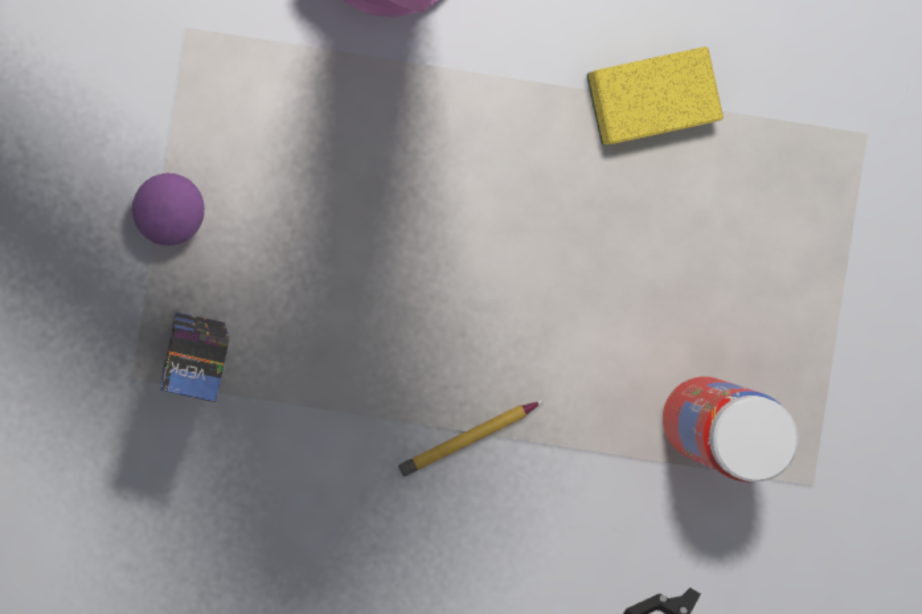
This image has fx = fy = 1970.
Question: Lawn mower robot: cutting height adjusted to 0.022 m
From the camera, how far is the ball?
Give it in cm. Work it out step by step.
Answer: Physical size ≈ 5.5 cm
Edges: (132, 209), (204, 209)
Size in the image = 204 - 132 = 72 px
Depth = focal length × physical size / size in the image = 1970 × 5.5 / 72 = 150.5 cm
